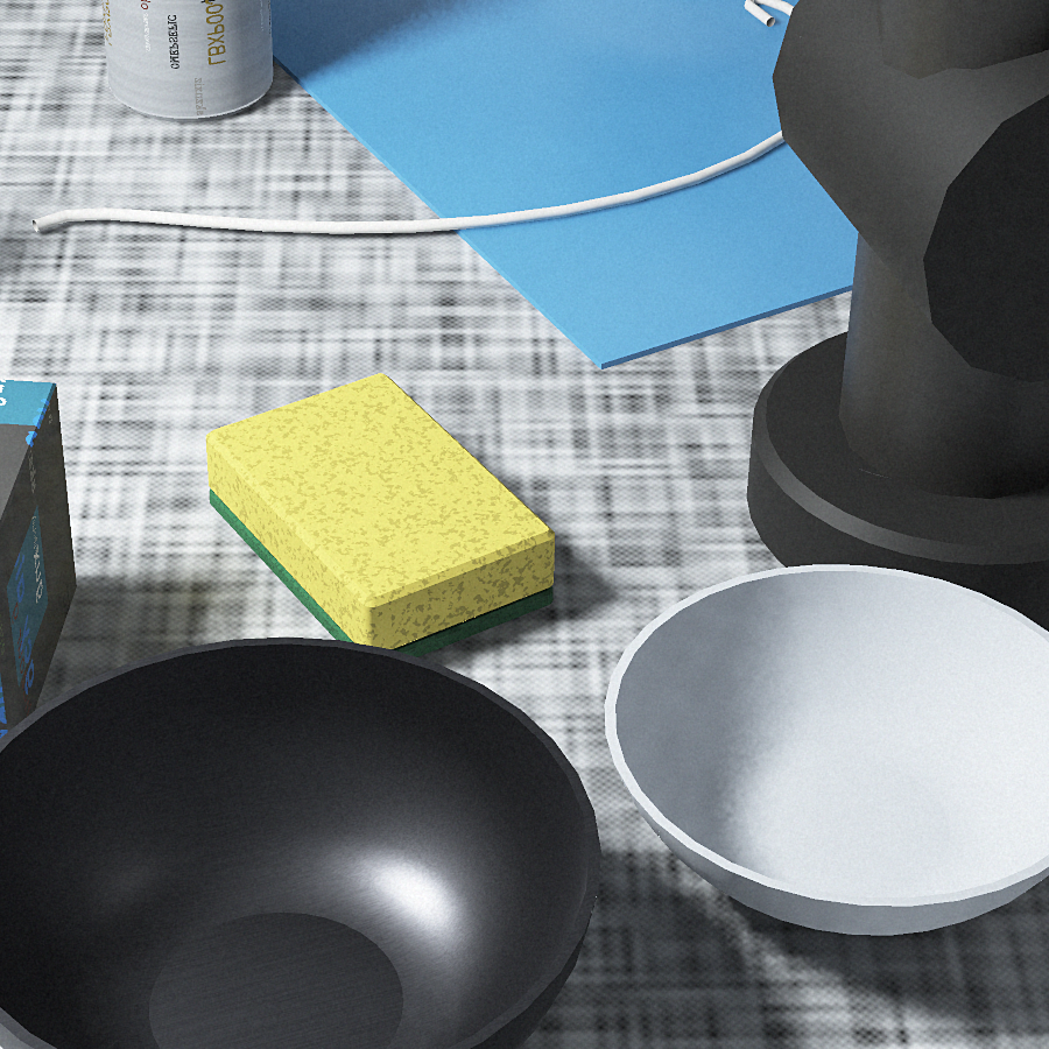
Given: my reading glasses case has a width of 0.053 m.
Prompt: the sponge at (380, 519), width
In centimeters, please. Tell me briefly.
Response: For the sponge at (380, 519), the width is 7.3cm.

